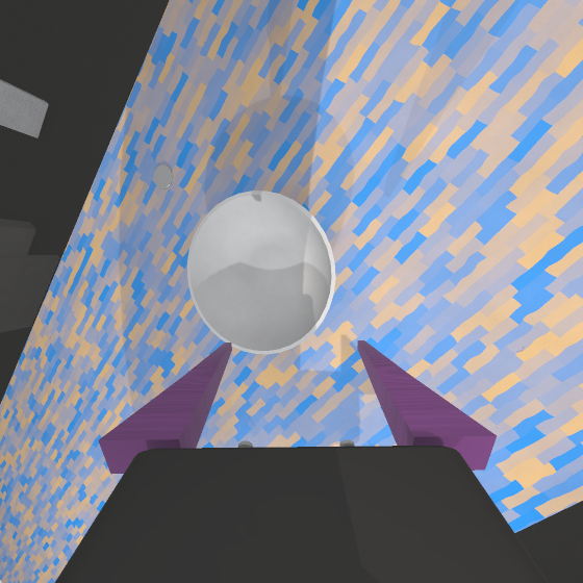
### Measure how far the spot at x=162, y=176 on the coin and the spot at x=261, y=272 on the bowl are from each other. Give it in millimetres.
153 mm

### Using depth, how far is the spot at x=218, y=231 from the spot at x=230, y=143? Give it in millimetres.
90 mm

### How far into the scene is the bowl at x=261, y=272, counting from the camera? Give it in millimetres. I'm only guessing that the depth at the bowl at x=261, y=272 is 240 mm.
234 mm

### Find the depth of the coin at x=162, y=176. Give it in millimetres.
258 mm

